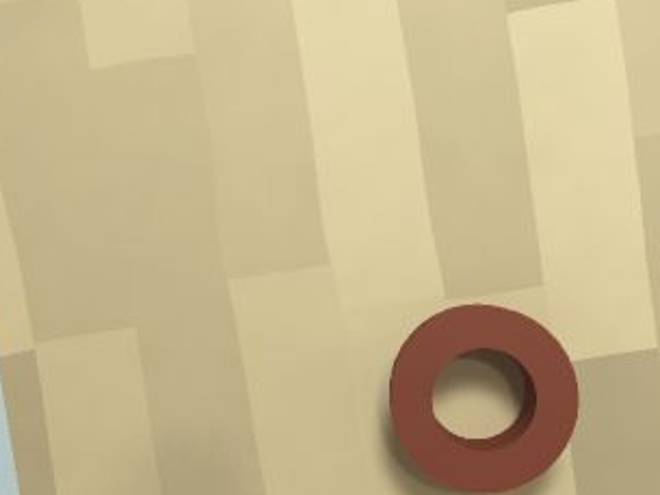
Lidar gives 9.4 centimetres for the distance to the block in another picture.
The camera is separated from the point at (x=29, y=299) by 26.6 centimetres.
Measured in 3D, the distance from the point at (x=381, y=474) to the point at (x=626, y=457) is 8.1 centimetres.
